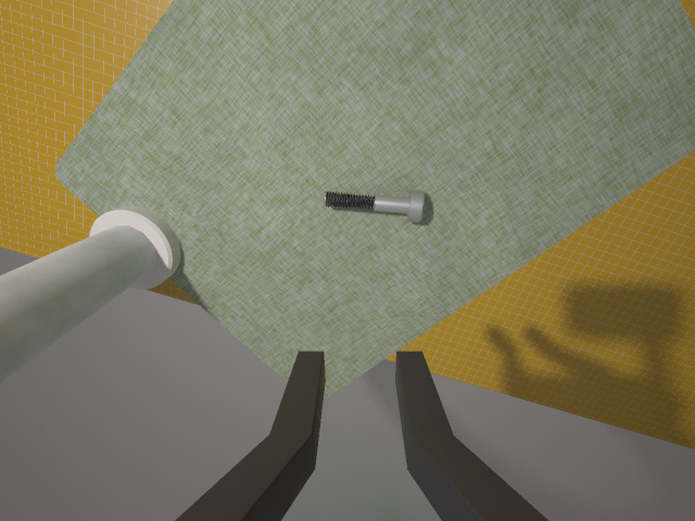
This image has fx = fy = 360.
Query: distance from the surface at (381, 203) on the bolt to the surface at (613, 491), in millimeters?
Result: They're about 2127 millimeters apart.
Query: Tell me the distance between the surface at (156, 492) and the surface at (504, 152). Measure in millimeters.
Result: 2381 millimeters
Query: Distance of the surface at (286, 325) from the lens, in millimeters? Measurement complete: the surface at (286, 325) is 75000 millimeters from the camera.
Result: It looks closer to 418 millimeters, so I'd double-check that 75000 millimeters.
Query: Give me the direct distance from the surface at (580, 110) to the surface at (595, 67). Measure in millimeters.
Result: Around 33 millimeters, point to point.
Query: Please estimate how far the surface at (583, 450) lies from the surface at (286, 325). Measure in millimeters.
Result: It's about 1798 millimeters.
